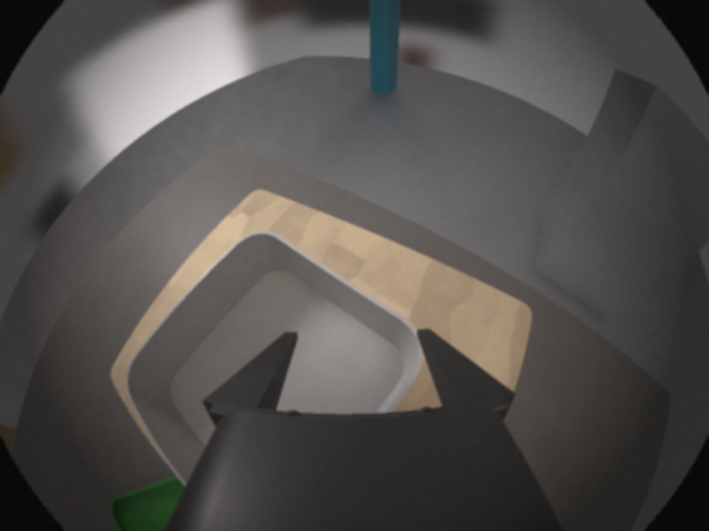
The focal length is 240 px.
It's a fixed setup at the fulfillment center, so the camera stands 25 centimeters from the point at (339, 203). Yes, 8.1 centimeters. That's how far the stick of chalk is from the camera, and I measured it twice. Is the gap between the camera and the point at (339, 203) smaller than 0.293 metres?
Yes
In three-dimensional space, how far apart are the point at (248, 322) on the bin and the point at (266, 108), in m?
2.026
